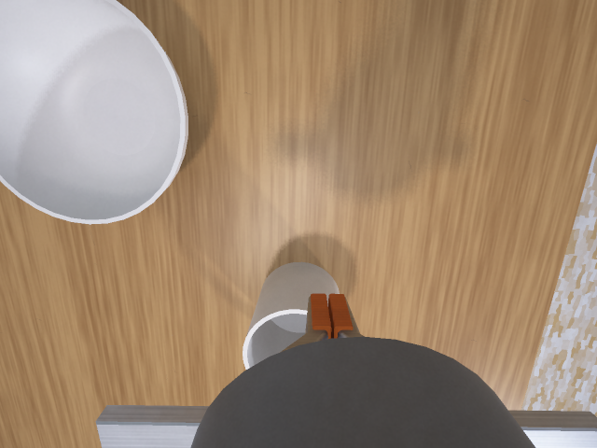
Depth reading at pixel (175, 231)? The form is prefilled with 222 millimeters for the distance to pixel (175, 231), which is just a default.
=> About 265 millimeters.
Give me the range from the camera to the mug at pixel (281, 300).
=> It's 209 millimeters away.
